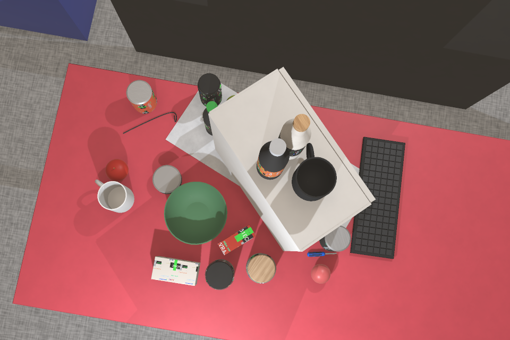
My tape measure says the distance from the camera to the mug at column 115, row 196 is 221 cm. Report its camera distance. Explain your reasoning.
Depth = 221.0 cm (as stated)
No estimate is needed, so the answer is 221.0 cm.
